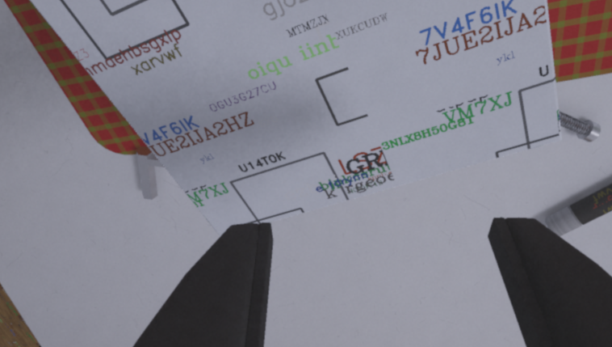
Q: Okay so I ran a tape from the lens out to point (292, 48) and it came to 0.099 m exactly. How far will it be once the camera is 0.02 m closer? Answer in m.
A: 0.079 m
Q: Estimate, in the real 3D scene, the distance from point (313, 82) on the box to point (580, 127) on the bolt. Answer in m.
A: 0.123 m
